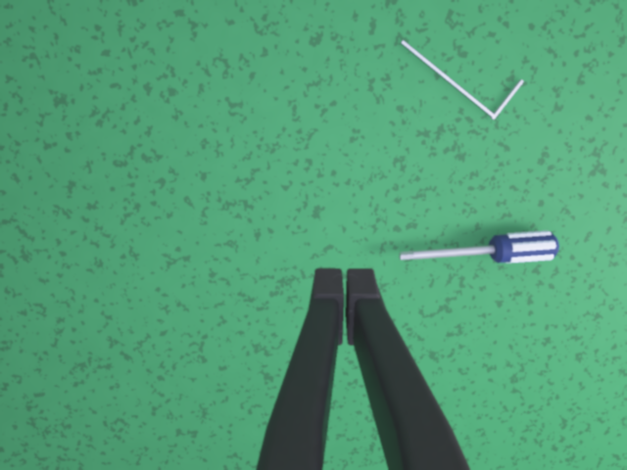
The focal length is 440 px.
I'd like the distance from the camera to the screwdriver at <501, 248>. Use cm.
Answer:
31.7 centimeters
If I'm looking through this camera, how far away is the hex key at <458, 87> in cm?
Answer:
30 centimeters
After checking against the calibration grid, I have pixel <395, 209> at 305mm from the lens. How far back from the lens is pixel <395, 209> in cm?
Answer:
30.5 centimeters
